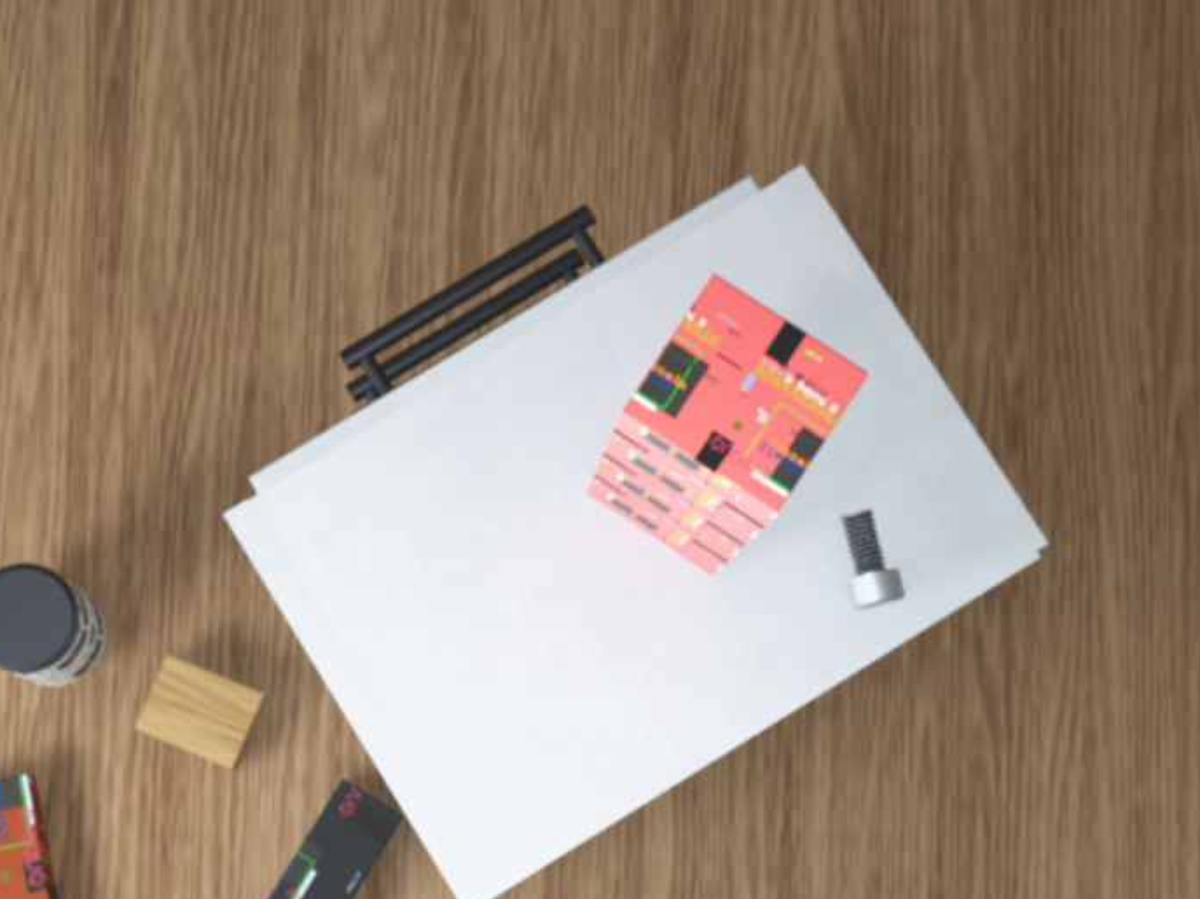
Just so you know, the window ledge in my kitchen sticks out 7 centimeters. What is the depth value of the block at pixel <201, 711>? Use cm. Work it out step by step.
Real size ≈ 6.9 cm
Endpoints: (150, 690), (251, 733)
Size in pixels = sqrt((251 - 150)^2 + (733 - 690)^2) = 110 px
Focal length ≈ 2430 px
Depth = focal length * real size / size in pixels = 2430 * 6.9 / 110 = 152.4 cm
